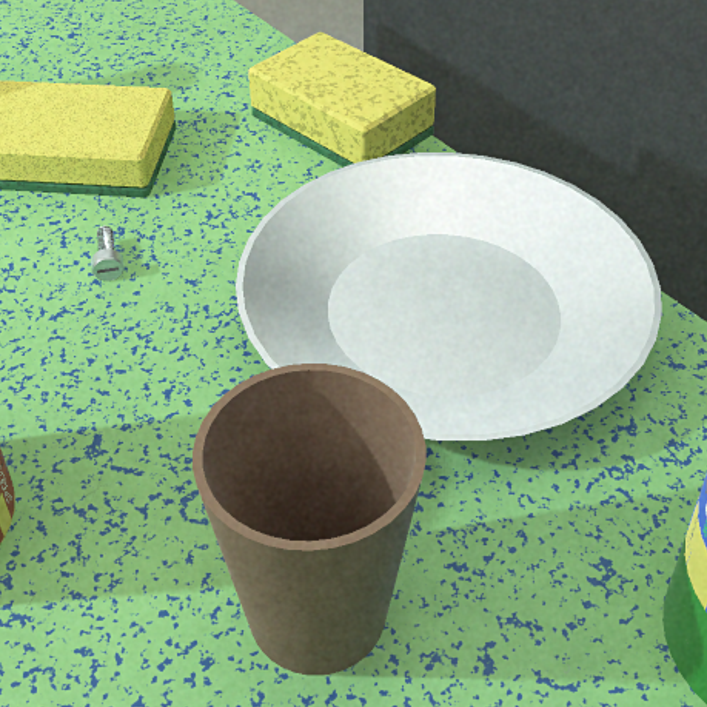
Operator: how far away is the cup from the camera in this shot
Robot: 37cm.
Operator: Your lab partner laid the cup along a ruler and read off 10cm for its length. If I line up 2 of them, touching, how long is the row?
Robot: That comes to 20cm.
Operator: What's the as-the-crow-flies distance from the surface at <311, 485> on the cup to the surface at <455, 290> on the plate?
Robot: 15.3cm
